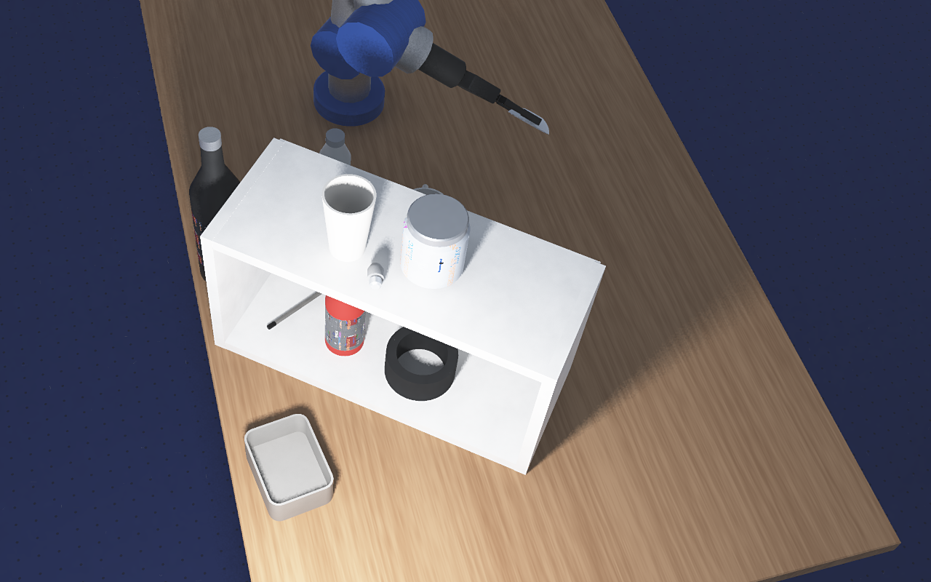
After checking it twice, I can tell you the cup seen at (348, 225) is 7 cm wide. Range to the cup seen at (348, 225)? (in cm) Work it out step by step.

Physical size ≈ 7.0 cm (your figure)
Endpoints: (325, 221), (372, 214)
Size in pixels = √((372 − 325)² + (221 − 214)²) = 48 px
Focal length ≈ 1100 px
Distance from the camera = focal length × physical size ÷ size in pixels = 1100 × 7.0 ÷ 48 = 160.4 cm
